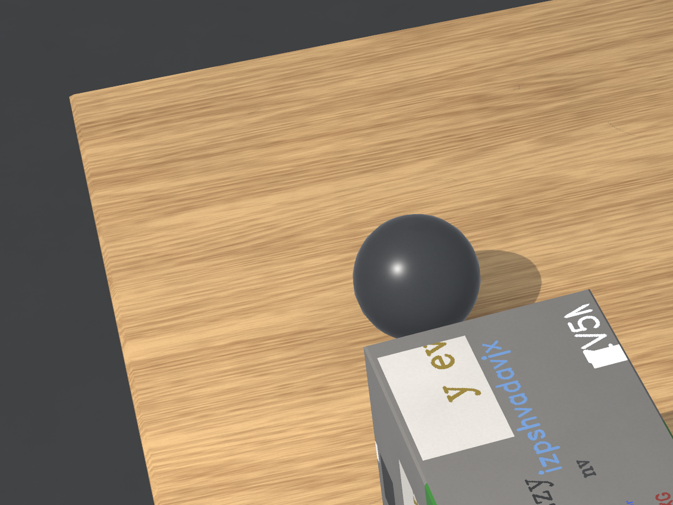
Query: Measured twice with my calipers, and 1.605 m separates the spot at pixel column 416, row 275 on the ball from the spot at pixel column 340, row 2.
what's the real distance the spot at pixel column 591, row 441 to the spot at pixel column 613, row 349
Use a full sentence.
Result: Measured in 3D, the distance from the spot at pixel column 591, row 441 to the spot at pixel column 613, row 349 is 0.039 m.
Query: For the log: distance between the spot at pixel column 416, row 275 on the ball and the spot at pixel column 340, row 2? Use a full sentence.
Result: A straight line from the spot at pixel column 416, row 275 on the ball to the spot at pixel column 340, row 2 would be 1.605 m long.
